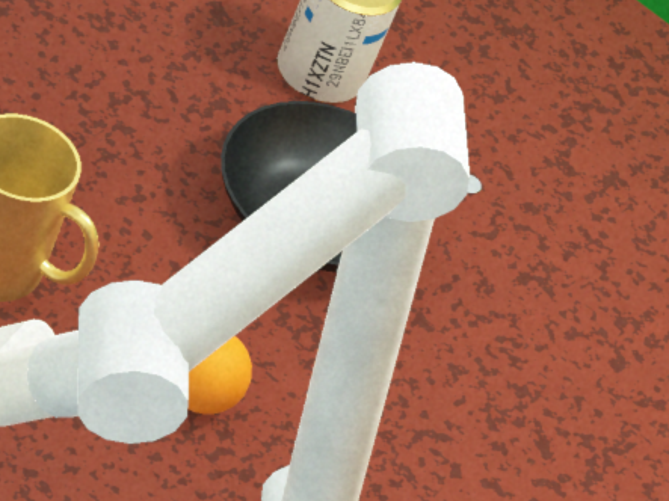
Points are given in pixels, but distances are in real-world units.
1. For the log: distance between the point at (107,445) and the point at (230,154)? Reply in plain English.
Estimated: 0.3 m.
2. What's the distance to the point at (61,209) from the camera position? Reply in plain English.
2.83 m or so.
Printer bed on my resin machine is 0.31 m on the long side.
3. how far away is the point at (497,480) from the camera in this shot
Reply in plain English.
About 2.91 m from the camera.
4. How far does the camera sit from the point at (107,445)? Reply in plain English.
2.82 m or so.
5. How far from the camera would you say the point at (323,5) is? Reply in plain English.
Roughly 3.06 m.
